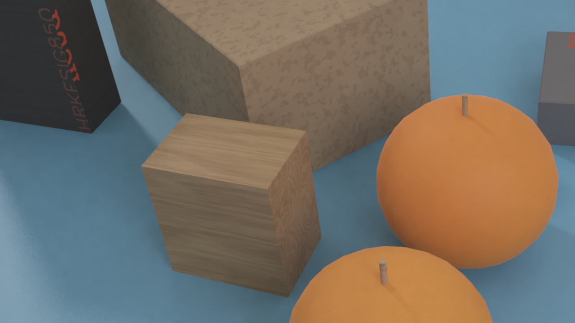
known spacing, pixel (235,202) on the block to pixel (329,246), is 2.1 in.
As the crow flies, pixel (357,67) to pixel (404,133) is 2.5 in.
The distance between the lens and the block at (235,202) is 10.8 in.
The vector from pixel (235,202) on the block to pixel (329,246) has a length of 2.1 in.
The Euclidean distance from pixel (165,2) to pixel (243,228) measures 4.6 in.
